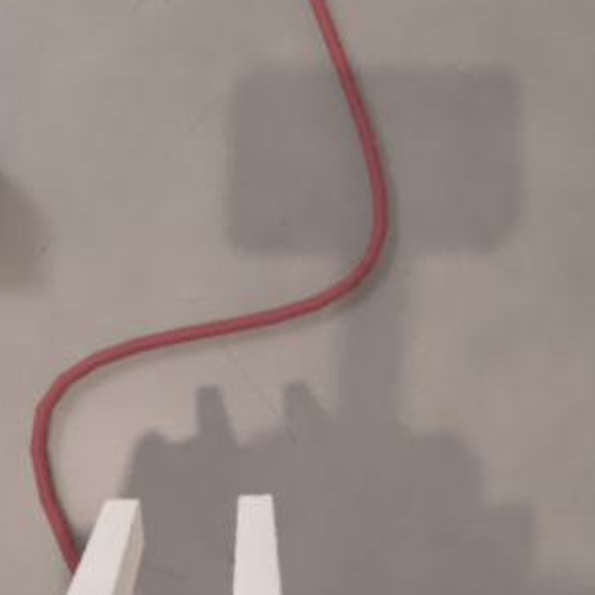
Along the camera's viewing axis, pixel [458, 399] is 21.3 centimetres out.
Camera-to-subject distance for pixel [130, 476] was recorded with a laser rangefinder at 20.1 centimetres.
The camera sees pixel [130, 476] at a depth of 20.1 centimetres.
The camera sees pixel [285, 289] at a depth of 21.1 centimetres.
